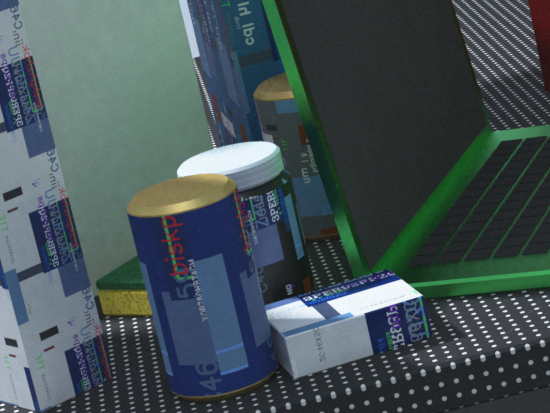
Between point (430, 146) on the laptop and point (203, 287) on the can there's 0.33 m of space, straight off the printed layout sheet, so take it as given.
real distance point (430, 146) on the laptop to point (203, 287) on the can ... 0.33 m
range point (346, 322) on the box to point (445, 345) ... 0.06 m
